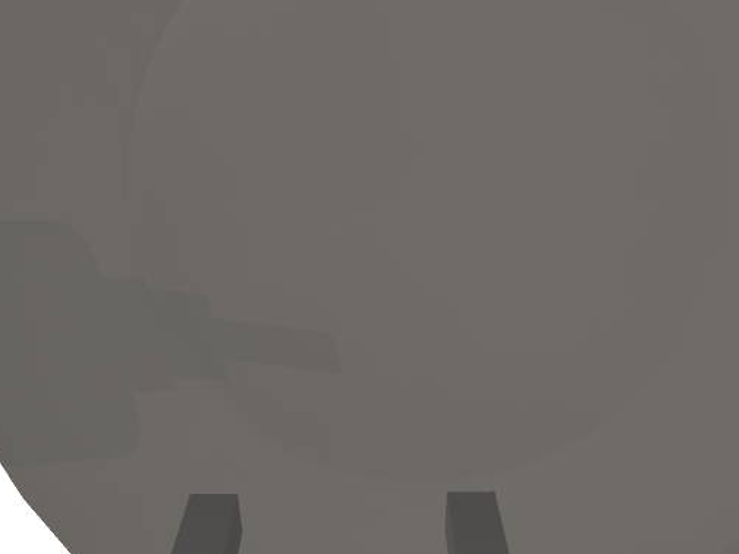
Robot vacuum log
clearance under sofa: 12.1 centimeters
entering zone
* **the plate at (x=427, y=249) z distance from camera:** 15.7 centimeters
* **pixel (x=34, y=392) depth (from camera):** 17.4 centimeters
